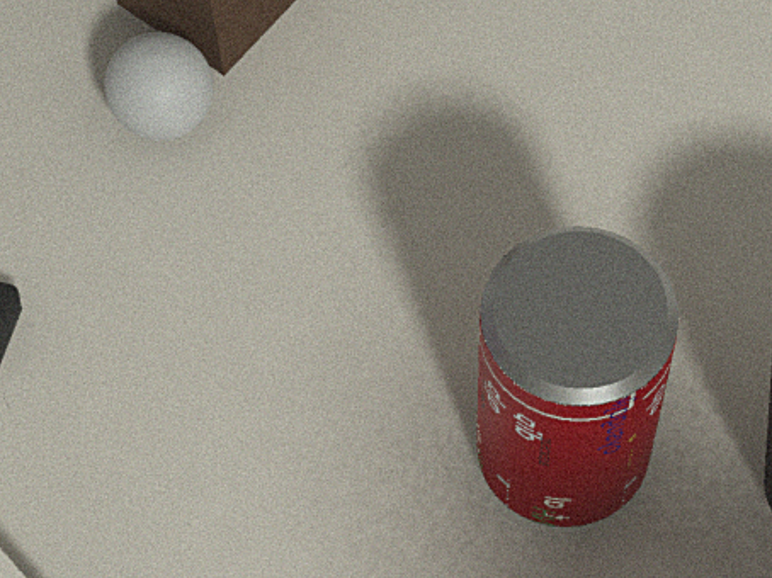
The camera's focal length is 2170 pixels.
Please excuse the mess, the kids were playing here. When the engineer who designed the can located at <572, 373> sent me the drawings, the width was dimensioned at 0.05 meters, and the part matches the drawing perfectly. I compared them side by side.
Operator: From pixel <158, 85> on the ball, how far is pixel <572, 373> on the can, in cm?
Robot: 18.5 cm
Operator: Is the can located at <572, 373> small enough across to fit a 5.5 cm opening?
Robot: yes
